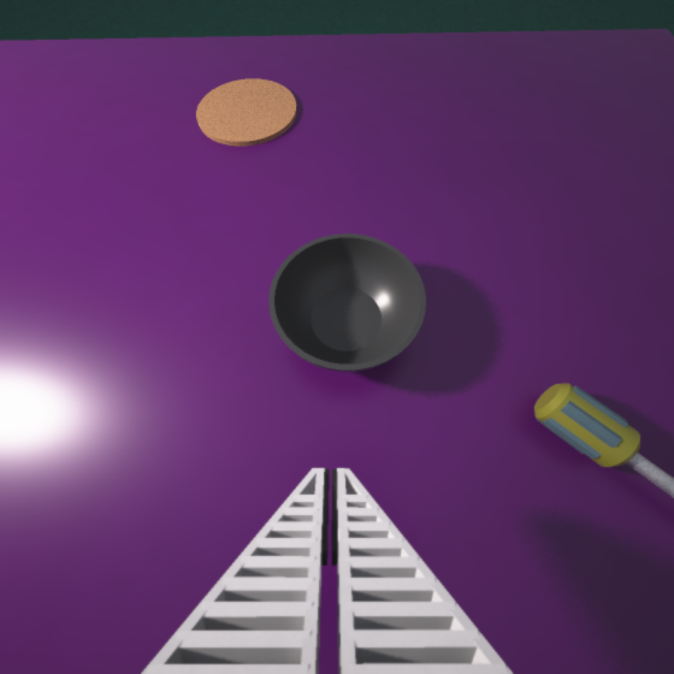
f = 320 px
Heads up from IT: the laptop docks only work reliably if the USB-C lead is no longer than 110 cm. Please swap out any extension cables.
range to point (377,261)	20 cm.
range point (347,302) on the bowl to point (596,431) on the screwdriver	14 cm.
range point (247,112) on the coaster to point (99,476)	30 cm.
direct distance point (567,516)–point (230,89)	41 cm.
